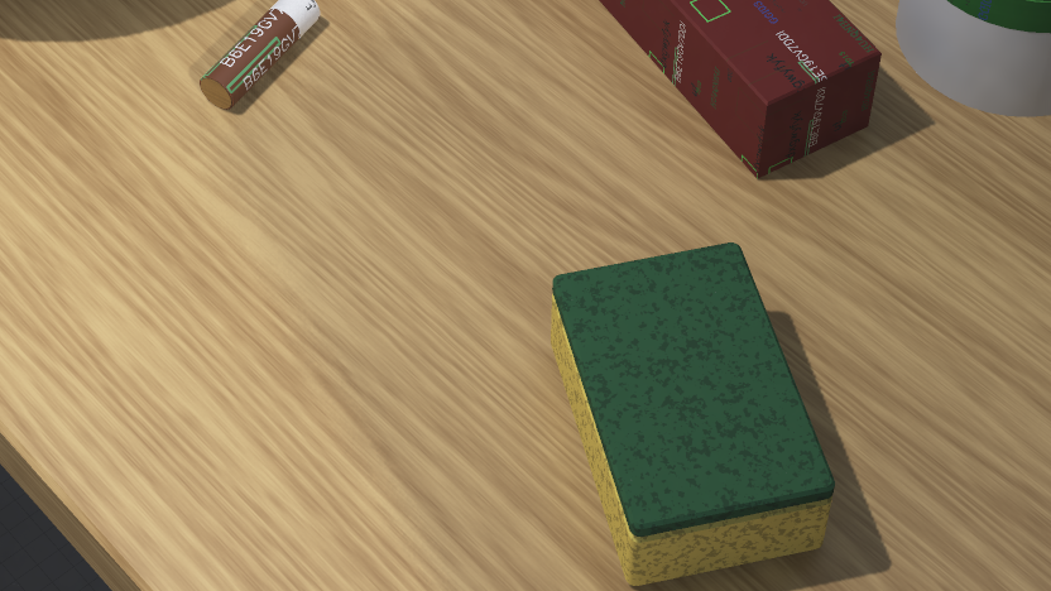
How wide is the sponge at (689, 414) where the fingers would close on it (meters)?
0.062 meters
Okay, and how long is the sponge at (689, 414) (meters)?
0.093 meters
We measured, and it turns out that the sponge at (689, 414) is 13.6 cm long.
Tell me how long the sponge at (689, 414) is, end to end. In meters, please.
0.136 meters
